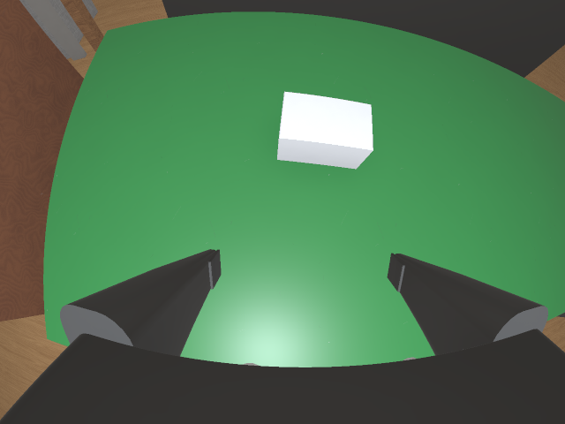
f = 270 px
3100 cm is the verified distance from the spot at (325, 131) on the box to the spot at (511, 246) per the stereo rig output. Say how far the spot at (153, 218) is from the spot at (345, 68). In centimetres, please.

About 30.9 cm.

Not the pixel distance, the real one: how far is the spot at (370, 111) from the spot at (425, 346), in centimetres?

About 27.6 cm.

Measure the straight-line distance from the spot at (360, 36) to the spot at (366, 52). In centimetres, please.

About 3.6 cm.

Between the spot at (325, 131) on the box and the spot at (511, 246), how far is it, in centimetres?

Roughly 32.6 cm. The 3100 cm figure must have the wrong number or unit.

